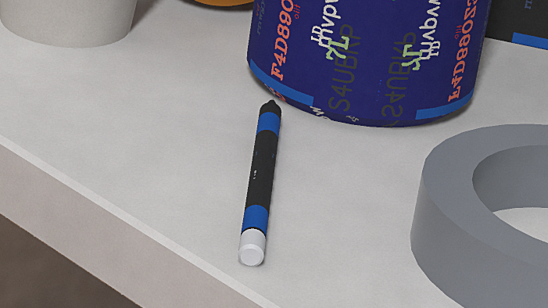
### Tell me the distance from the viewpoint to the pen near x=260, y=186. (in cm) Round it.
59 cm

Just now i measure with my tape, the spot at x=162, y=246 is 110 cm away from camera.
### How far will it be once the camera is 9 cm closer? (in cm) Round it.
101 cm

